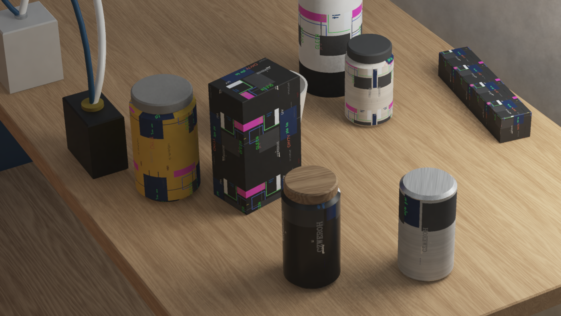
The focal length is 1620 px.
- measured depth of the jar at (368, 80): 7 feet
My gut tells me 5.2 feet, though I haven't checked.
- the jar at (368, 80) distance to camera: 7 feet
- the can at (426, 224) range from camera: 6.1 feet
